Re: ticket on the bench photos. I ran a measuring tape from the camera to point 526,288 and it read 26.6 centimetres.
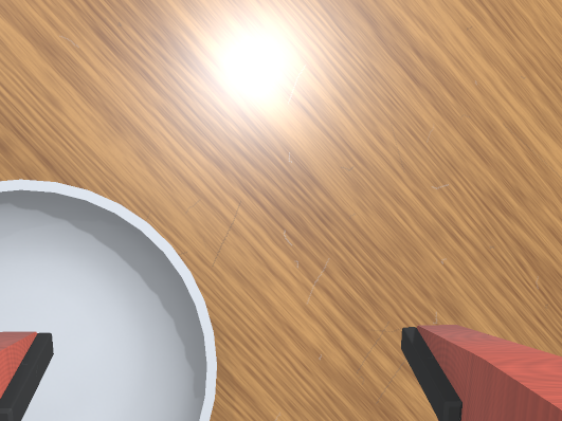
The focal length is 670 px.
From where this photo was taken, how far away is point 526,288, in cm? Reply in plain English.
You said it's 26.6 centimetres.
